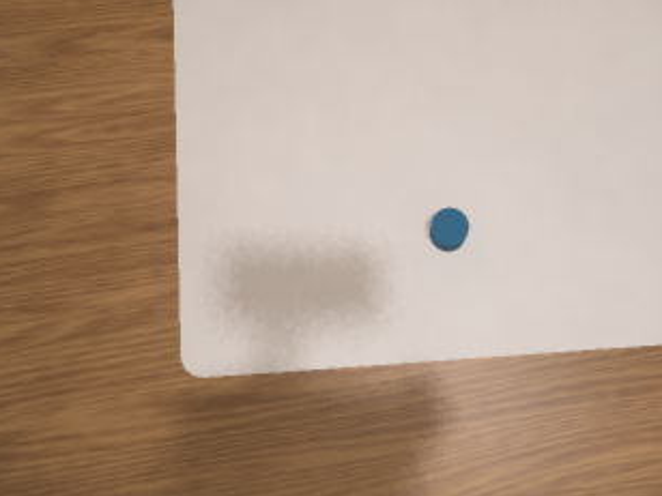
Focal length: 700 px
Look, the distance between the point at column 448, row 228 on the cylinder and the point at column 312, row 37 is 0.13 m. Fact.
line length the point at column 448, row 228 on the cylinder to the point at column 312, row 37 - 0.13 m
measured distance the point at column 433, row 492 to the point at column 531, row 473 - 0.05 m
